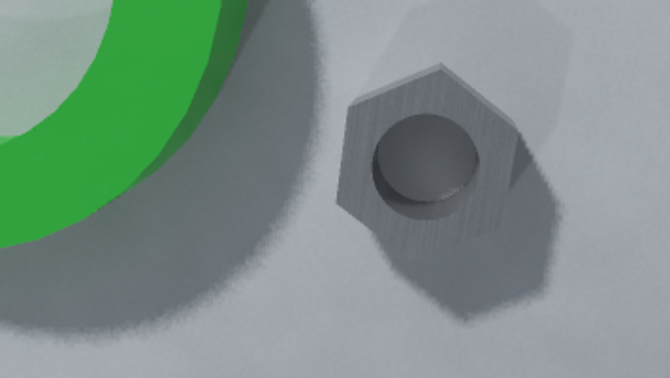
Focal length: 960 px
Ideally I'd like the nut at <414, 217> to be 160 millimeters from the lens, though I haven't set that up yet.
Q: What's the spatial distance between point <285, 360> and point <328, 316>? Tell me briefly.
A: It comes to 14 millimeters.
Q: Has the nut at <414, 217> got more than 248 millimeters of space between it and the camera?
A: No.
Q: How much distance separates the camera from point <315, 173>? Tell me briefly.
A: Maybe 201 millimeters.
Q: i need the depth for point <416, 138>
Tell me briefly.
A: It's 197 millimeters away.
